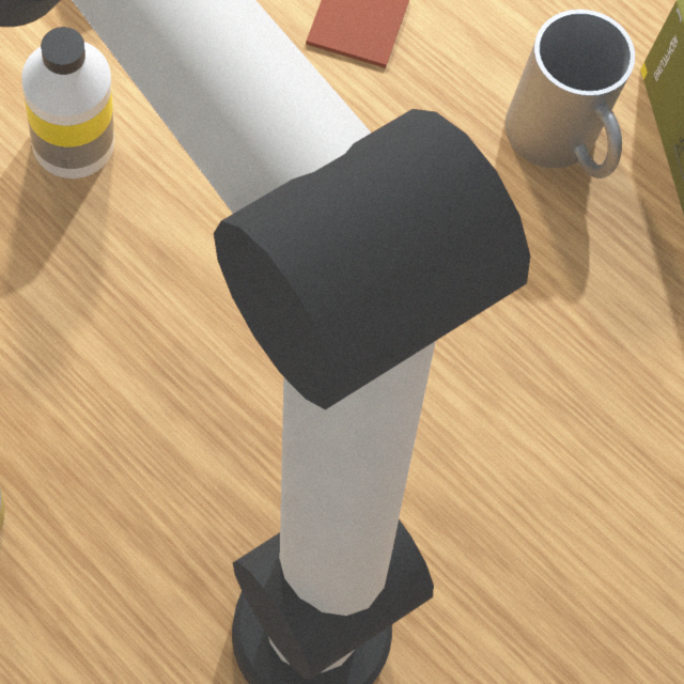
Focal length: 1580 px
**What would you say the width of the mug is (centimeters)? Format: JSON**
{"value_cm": 6.9}

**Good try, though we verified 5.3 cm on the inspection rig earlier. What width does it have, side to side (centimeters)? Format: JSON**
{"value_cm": 5.3}

